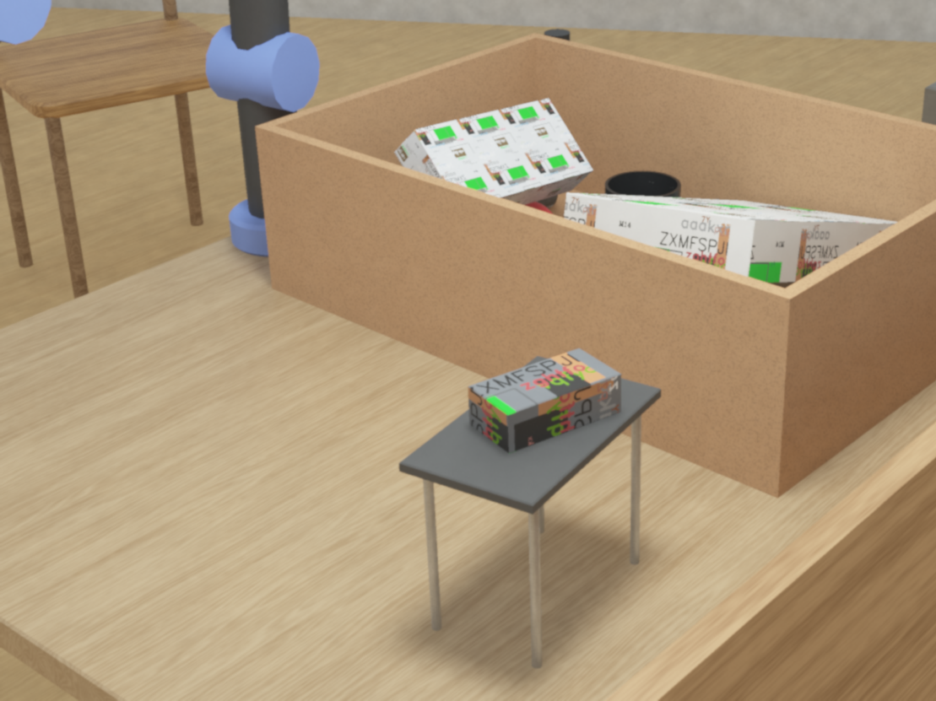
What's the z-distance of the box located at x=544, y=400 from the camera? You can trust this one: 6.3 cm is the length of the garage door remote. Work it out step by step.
True size ≈ 10.4 cm
Edge pixels: (471, 425), (620, 374)
Size in pixels = √((620 − 471)² + (425 − 374)²) = 157 px
Focal length ≈ 1570 px
Depth = focal length × true size / size in pixels = 1570 × 10.4 / 157 = 104.0 cm
